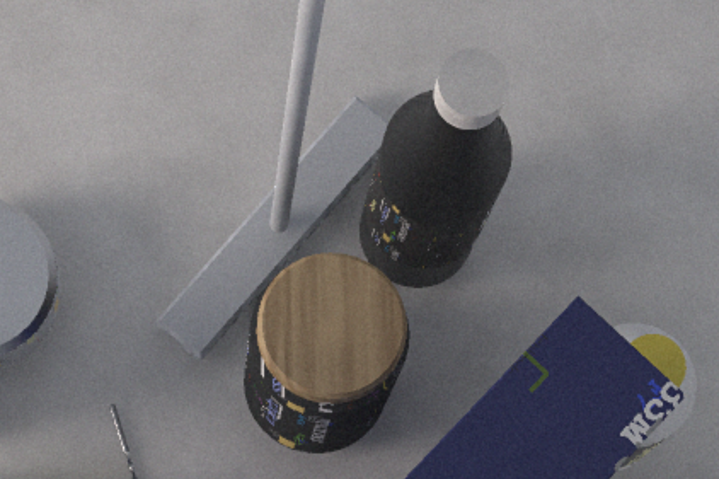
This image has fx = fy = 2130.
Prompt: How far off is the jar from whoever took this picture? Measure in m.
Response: 0.957

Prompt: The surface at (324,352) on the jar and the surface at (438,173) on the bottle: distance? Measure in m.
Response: 0.095

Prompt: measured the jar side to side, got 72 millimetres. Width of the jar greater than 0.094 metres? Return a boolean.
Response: false

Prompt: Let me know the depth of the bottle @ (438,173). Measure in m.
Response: 0.953

